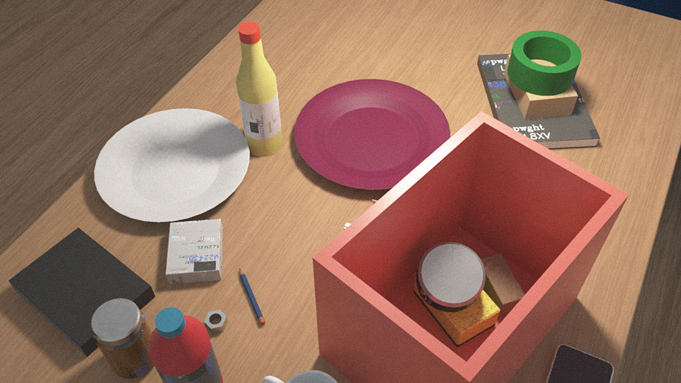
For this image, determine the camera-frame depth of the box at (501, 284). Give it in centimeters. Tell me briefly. Roughly 87.9 cm.
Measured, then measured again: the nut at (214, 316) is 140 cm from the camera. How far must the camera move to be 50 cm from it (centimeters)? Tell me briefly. That comes to 90 cm.
